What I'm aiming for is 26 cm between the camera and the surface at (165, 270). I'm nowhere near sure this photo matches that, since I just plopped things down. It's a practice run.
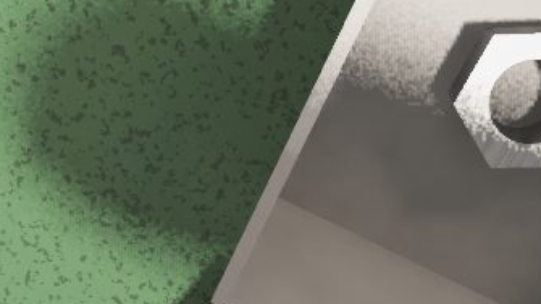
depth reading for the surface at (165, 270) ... 25 cm.
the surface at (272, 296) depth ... 17 cm.
